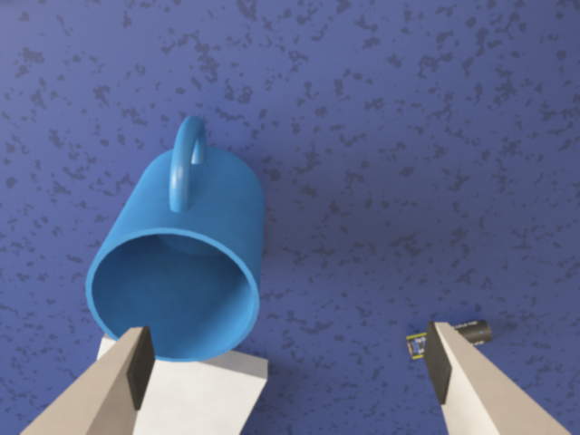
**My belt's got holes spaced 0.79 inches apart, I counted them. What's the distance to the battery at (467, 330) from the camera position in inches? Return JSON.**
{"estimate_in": 15.7}

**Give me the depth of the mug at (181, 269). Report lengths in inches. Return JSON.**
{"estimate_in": 13.7}

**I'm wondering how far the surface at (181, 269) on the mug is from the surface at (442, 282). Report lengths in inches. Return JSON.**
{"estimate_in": 8}

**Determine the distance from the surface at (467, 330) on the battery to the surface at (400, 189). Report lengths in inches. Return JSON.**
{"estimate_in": 5.4}

